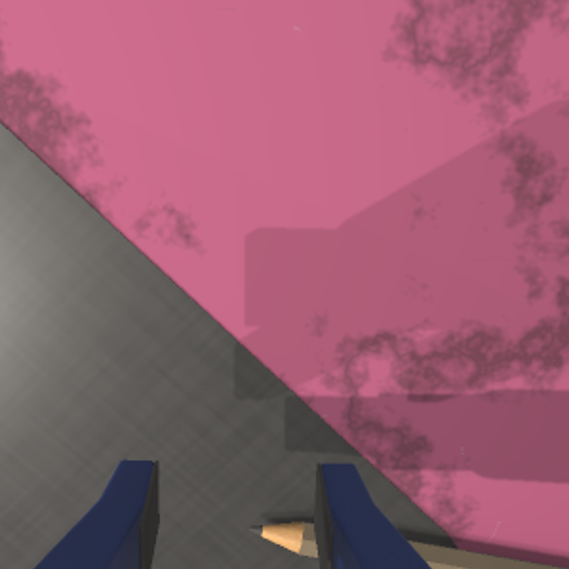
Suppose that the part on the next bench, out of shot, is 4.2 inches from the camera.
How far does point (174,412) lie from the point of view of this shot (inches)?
8.6 inches

